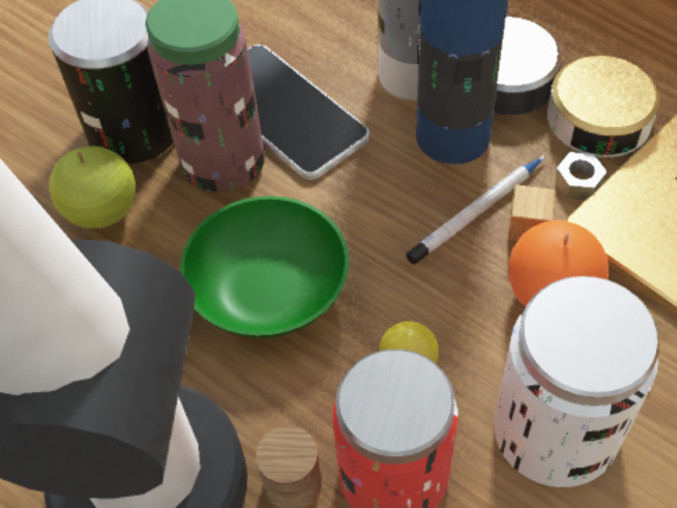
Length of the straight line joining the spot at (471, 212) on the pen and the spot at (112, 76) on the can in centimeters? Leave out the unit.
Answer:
27.4
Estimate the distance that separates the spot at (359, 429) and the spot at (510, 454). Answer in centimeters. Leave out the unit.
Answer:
13.3
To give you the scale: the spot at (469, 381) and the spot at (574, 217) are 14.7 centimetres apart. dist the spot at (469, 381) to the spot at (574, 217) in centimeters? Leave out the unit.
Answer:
14.7
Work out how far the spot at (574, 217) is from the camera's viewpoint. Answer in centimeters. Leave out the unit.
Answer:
66.5
